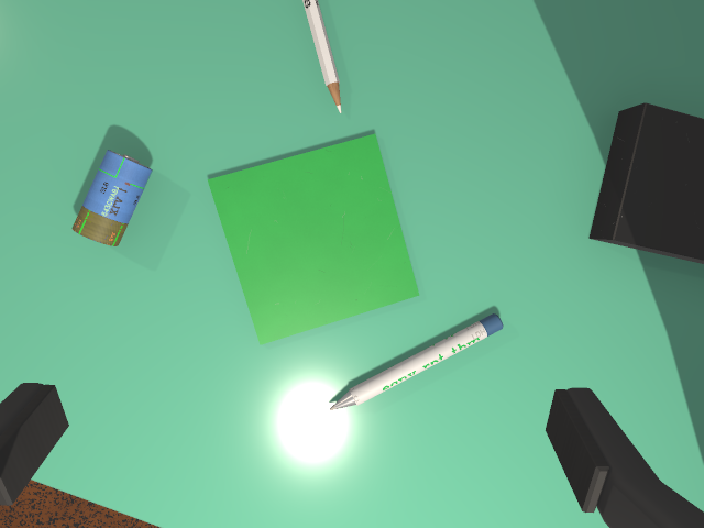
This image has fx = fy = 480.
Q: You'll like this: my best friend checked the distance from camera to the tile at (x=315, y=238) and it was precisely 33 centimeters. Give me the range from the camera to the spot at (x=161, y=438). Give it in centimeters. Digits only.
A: 33.3
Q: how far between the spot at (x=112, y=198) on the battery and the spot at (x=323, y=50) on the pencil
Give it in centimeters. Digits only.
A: 16.2
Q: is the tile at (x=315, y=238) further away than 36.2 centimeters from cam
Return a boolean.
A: False
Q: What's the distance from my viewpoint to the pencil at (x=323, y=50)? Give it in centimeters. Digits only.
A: 31.6
